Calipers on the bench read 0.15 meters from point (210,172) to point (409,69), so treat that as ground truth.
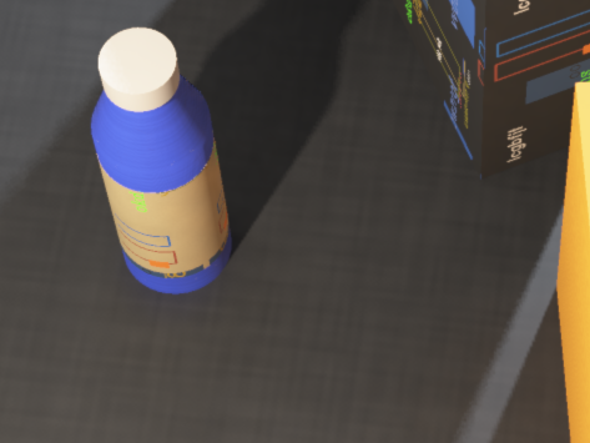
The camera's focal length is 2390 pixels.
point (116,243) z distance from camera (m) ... 1.05
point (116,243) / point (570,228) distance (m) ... 0.22
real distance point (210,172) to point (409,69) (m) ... 0.15
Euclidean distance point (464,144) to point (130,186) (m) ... 0.18
